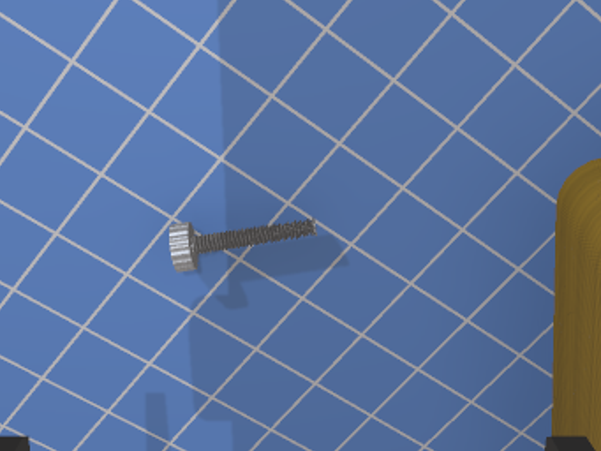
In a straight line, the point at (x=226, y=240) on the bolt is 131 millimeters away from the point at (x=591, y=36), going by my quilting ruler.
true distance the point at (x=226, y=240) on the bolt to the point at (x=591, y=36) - 131 millimeters
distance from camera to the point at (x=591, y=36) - 256 millimeters
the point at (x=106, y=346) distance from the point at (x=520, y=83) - 168 millimeters
